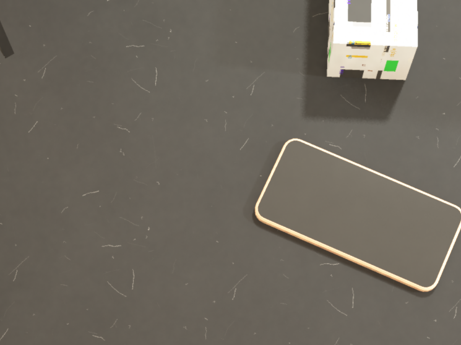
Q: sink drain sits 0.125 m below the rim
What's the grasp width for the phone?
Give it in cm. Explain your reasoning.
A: Depth ~ 94.4 cm
Endpoints: (341, 256), (377, 172)
Span in the image = sqrt((377 - 341)**2 + (256 - 172)**2) = 91 px
Focal length ~ 1160 px
True span = depth * span in the image / focal length = 94.4 * 91 / 1160 = 7.4 cm
